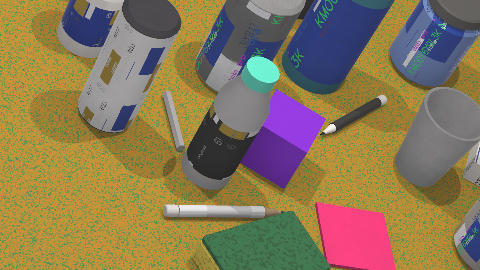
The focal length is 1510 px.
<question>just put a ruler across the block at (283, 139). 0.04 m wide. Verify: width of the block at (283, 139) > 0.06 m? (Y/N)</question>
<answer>N</answer>
